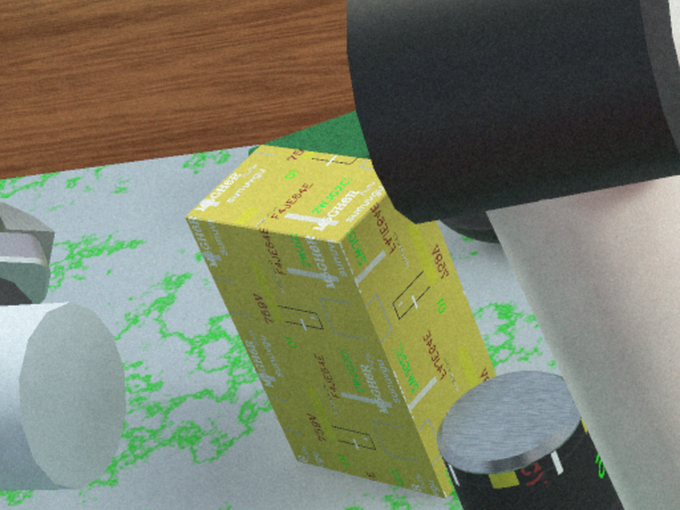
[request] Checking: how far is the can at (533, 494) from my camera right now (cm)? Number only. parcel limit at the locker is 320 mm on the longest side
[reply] 108.7
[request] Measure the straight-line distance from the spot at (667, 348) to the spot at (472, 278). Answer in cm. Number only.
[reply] 60.3
